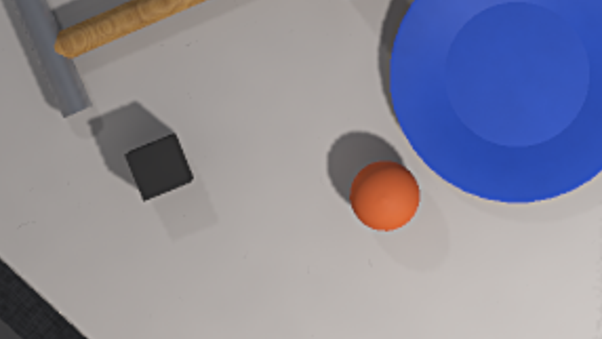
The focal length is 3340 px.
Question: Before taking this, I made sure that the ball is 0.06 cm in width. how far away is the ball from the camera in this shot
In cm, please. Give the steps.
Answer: 0.06 cm can't be right, so I'll go by the picture.
Real size ≈ 5.5 cm
Edges: (350, 195), (417, 195)
Size in the image = 417 − 350 = 67 px
Depth = focal length × real size / size in the image = 3340 × 5.5 / 67 = 274.2 cm
